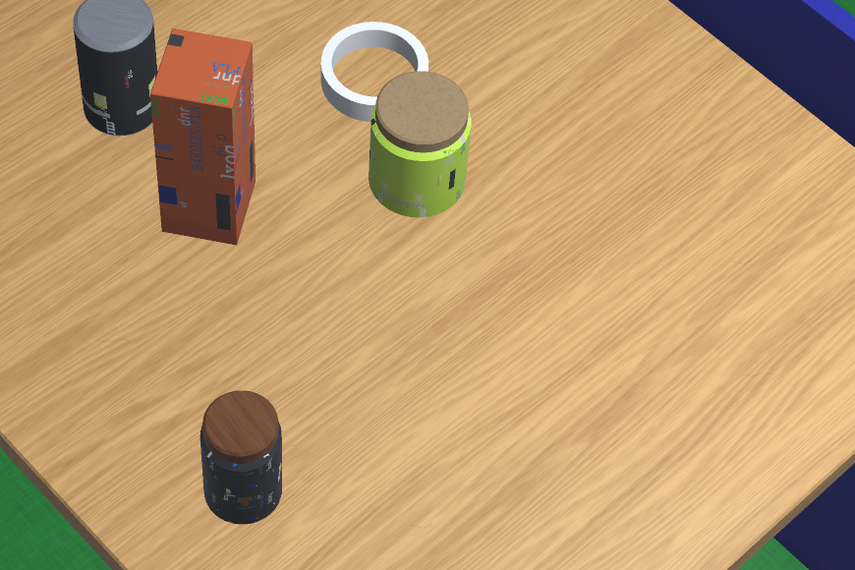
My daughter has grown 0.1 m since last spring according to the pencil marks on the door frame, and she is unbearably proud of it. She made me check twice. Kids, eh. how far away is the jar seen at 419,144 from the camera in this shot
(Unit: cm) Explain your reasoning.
Real size ~ 12.4 cm
Opposite edges: (411, 216), (426, 72)
Apparent size = sqrt((426 - 411)**2 + (216 - 72)**2) = 145 px
Focal length ~ 2200 px
Depth = focal length * real size / apparent size = 2200 * 12.4 / 145 = 188.1 cm
